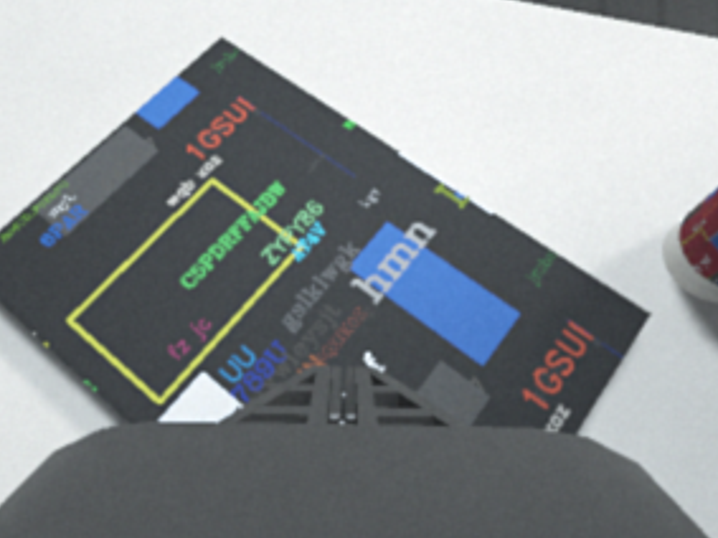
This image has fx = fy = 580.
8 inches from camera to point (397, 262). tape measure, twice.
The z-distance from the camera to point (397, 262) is 8 inches.
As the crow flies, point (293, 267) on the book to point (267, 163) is 1.7 inches.
